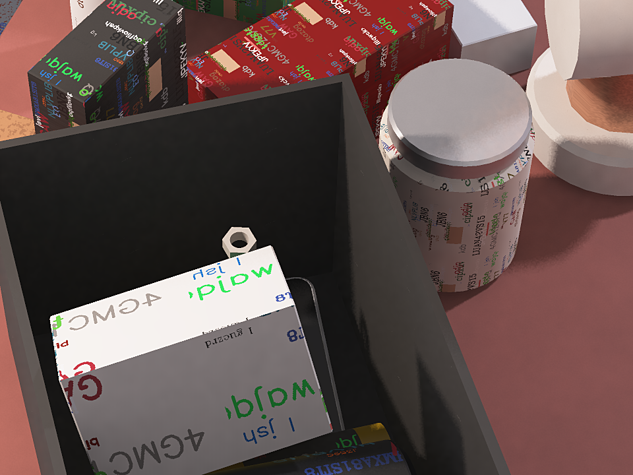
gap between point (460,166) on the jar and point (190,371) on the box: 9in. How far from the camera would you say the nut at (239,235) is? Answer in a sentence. The distance between the lens and the nut at (239,235) is 40in.
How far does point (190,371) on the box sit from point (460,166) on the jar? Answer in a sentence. A straight line from point (460,166) on the jar to point (190,371) on the box would be 9in long.
